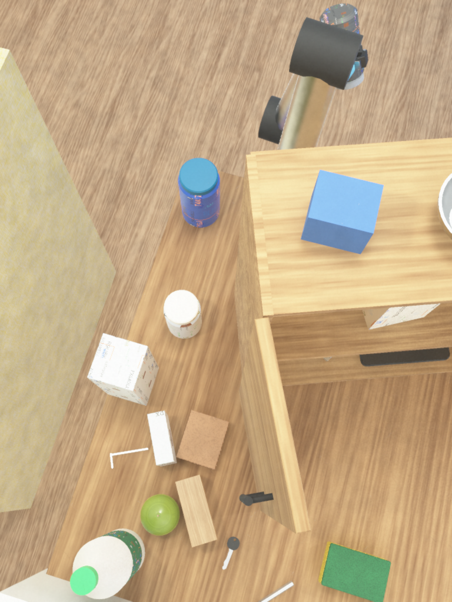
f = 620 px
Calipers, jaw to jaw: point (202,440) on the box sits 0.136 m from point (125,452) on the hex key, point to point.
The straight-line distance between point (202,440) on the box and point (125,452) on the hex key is 0.136 m.
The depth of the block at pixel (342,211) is 0.578 m.
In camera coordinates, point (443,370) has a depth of 1.088 m.
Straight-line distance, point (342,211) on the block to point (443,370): 0.615 m.
